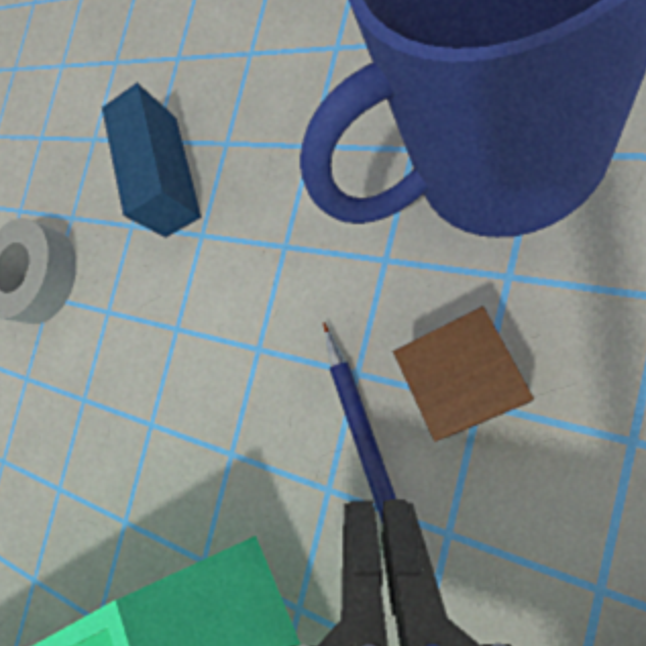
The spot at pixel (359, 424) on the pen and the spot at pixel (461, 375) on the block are 54 mm apart.
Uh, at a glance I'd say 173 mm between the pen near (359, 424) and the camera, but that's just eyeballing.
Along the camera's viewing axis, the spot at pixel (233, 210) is 245 mm out.
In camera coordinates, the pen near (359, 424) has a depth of 186 mm.
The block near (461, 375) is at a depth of 150 mm.
